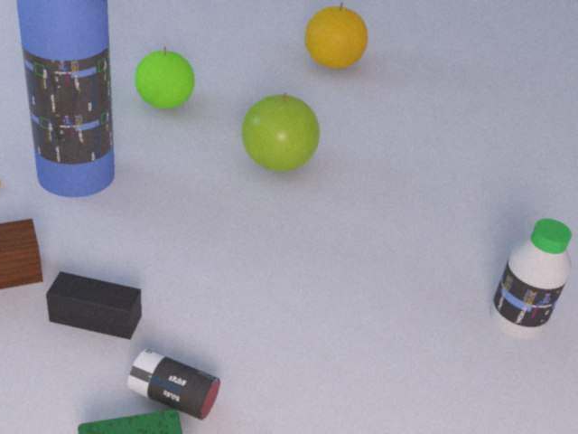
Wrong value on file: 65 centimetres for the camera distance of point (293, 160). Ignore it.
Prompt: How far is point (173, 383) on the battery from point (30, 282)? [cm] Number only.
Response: 18.3

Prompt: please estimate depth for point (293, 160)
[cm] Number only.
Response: 81.2

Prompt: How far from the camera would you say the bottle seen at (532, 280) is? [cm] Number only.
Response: 65.3

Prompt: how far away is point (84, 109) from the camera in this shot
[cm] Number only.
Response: 72.1

